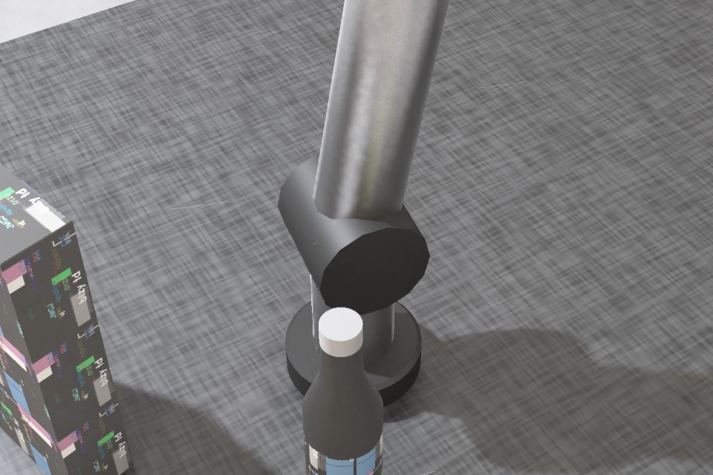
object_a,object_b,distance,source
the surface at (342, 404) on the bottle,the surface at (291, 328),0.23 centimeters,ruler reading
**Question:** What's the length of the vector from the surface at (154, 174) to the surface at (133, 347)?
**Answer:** I get 24.2 centimeters.

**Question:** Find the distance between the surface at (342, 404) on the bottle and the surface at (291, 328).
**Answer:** 0.23 centimeters can't be right. It looks like about 23.2 centimeters.

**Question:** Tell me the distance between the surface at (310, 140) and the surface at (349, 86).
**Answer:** It comes to 46.5 centimeters.

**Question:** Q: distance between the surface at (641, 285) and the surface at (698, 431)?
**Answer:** It's about 17.3 centimeters.

